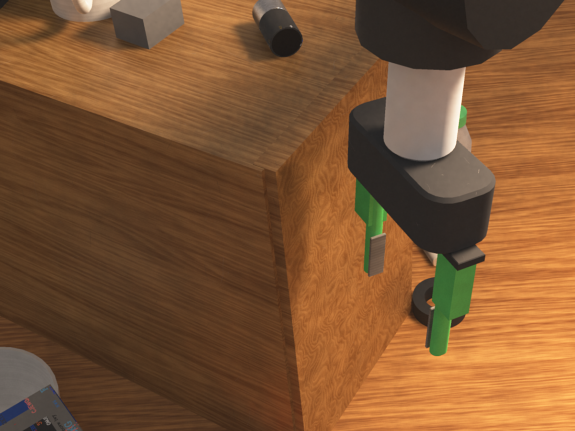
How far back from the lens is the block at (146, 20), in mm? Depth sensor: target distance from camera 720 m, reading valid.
Roughly 718 millimeters. The 720 m figure must have the wrong number or unit.
